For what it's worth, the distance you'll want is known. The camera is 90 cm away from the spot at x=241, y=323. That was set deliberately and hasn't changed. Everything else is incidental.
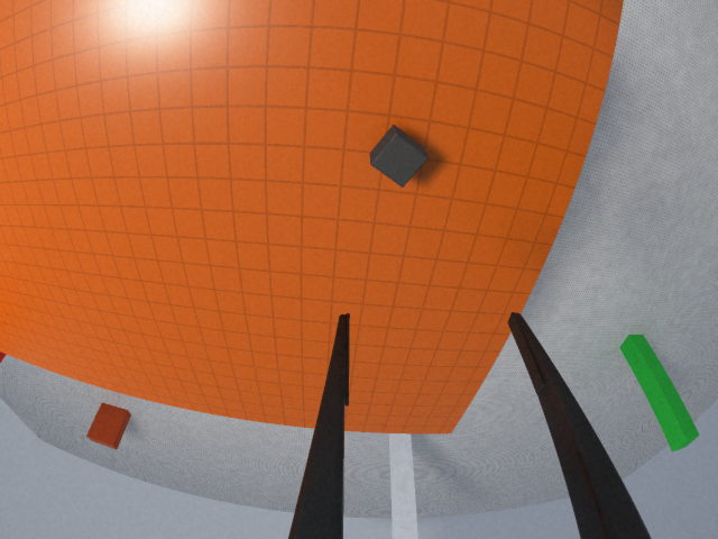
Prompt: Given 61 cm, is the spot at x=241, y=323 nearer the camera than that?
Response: no

